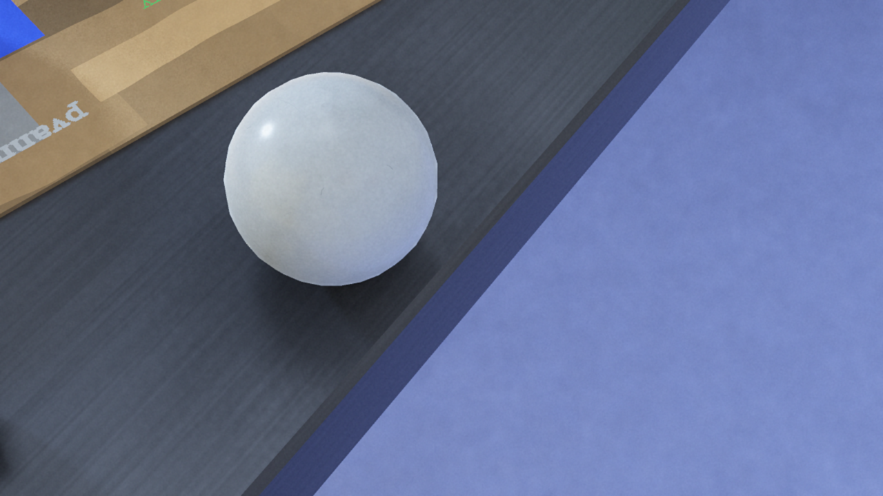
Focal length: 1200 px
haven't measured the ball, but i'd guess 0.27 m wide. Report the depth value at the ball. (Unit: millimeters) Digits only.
220
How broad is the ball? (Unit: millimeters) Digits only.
41
